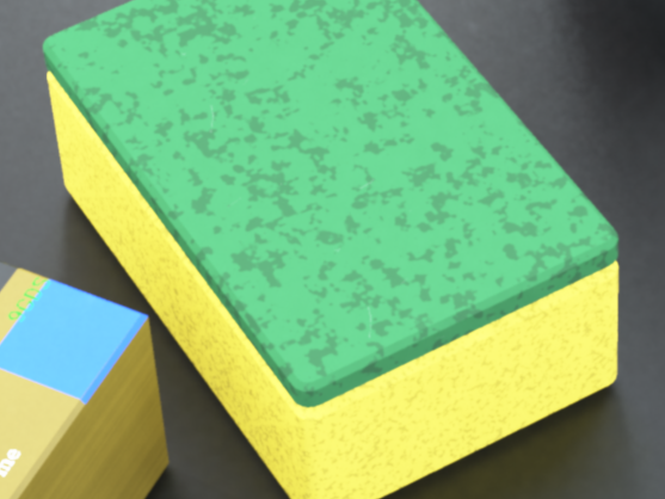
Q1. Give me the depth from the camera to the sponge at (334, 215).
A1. 556 mm

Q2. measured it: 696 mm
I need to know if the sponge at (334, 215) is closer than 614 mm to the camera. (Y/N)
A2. N

